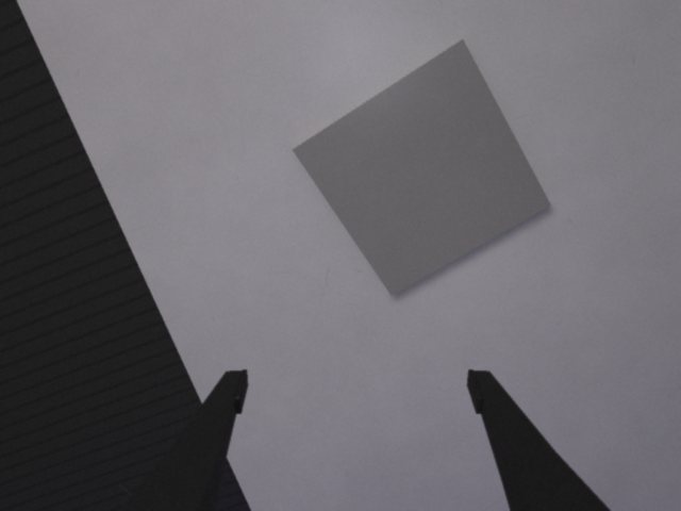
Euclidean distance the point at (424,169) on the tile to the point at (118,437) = 22 centimetres
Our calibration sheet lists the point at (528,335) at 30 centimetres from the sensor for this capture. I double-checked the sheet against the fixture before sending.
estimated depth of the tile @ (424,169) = 27 centimetres
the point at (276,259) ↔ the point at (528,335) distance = 13 centimetres
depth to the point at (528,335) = 30 centimetres
